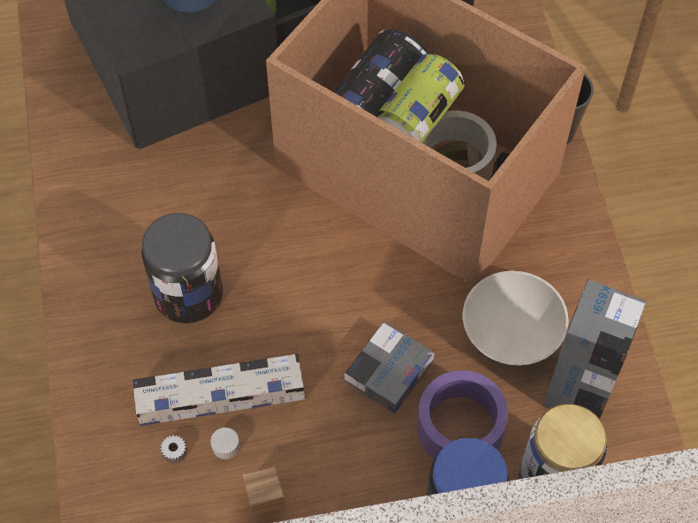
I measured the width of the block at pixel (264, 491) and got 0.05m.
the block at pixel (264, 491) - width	0.05m
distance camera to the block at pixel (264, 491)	1.94m
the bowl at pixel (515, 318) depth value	2.12m
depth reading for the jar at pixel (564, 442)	1.84m
